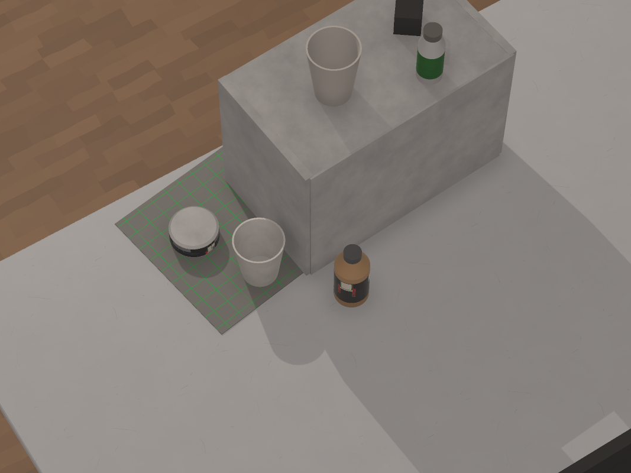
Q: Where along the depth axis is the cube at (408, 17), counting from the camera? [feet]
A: roughly 9.9 feet
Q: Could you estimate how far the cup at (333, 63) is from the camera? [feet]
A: roughly 9.8 feet
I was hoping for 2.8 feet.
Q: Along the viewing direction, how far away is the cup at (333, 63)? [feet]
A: roughly 9.8 feet
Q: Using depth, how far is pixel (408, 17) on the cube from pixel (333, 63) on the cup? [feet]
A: roughly 0.5 feet
